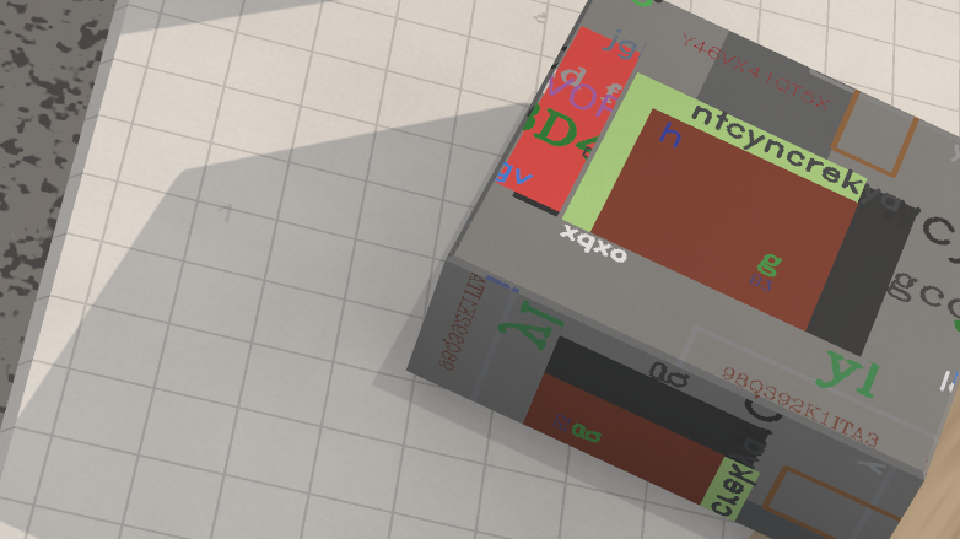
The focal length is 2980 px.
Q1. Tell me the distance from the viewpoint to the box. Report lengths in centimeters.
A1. Around 45.3cm.

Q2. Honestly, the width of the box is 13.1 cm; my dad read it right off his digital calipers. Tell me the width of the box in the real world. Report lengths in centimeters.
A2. 13.1cm.

